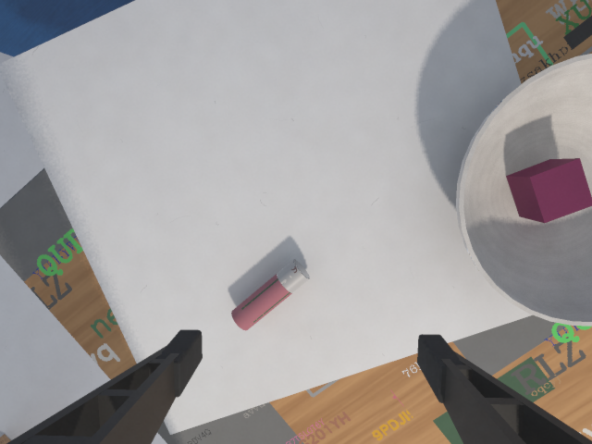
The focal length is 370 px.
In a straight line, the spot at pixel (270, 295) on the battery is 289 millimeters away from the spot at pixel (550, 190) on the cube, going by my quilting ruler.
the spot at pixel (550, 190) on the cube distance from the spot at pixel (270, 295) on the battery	289 millimeters
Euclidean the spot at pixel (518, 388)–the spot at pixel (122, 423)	459 millimeters
